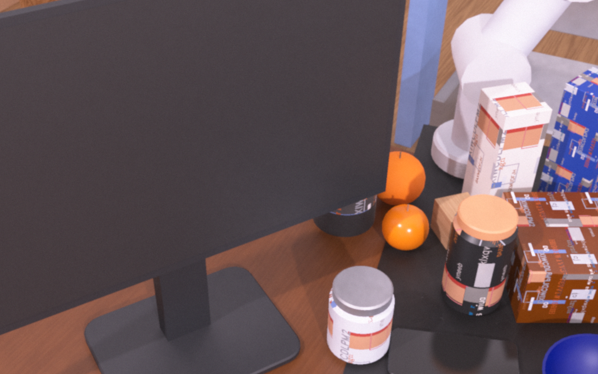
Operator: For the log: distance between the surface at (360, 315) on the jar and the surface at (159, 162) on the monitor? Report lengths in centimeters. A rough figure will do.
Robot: 28
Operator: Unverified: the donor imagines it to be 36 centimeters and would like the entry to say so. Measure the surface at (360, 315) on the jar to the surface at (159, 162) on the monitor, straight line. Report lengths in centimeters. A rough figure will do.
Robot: 28
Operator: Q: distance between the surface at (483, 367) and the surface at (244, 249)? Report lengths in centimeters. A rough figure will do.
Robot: 35
